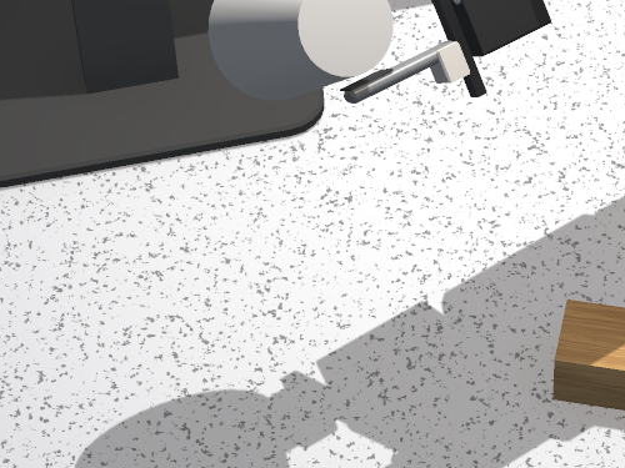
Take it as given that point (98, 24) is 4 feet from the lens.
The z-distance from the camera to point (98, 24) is 4 feet.
